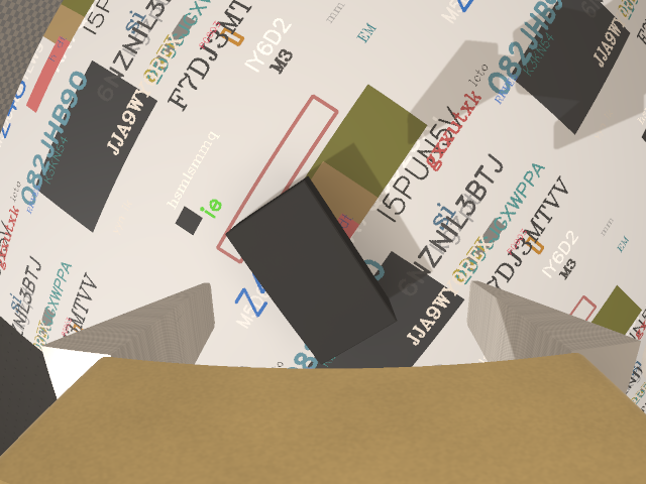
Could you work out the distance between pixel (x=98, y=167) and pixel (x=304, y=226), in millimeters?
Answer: My estimate is 160 mm.
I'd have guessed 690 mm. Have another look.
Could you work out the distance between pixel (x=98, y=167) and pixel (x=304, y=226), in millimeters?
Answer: I'd say 160 mm.
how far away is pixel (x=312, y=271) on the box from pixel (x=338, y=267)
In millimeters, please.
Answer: Close to 15 mm.
